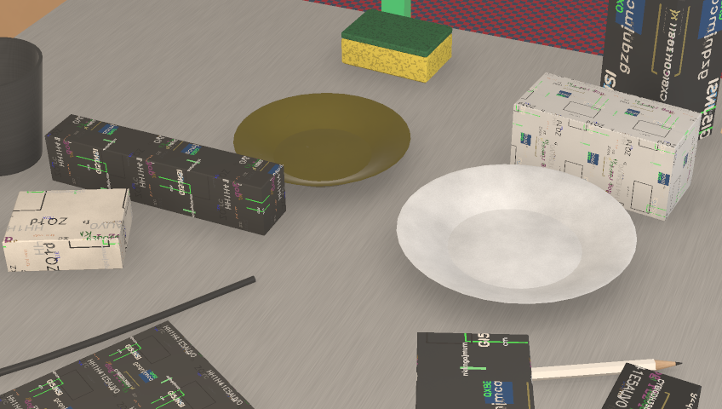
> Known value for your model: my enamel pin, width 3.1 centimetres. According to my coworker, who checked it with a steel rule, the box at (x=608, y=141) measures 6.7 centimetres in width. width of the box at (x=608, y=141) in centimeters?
6.7
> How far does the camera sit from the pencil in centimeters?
75.1
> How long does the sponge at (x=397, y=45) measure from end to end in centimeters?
9.1
